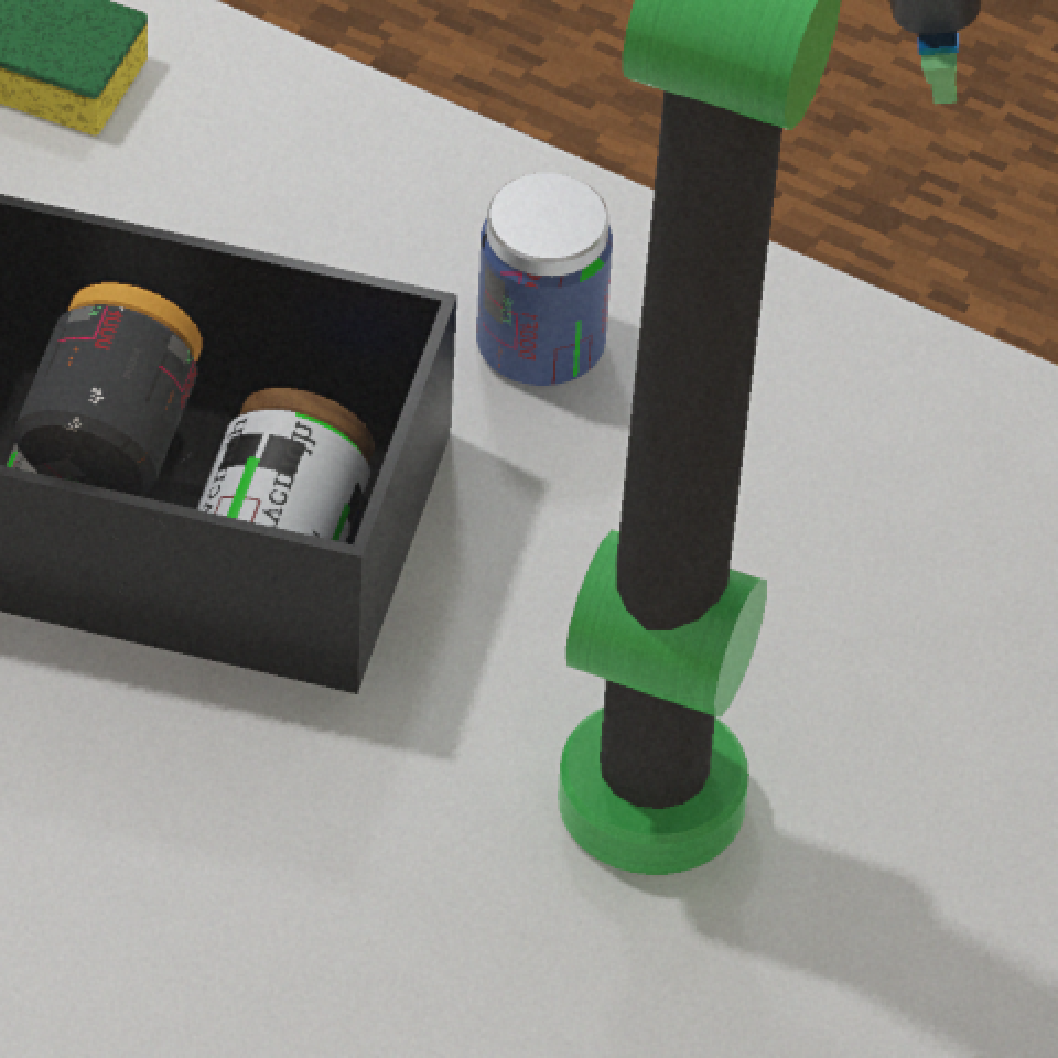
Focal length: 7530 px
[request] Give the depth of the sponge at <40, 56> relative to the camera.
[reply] The depth is 4.46 m.
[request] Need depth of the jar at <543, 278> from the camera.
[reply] 4.27 m, roughly.
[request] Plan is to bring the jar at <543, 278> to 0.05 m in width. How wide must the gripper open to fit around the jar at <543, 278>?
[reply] I'd say 0.07 m.
